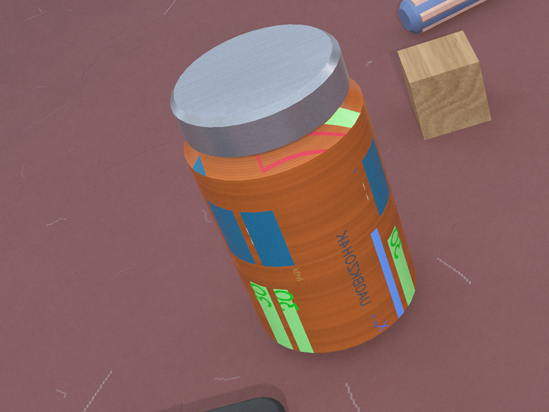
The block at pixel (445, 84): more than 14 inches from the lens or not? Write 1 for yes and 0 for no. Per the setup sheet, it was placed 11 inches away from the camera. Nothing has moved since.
0.

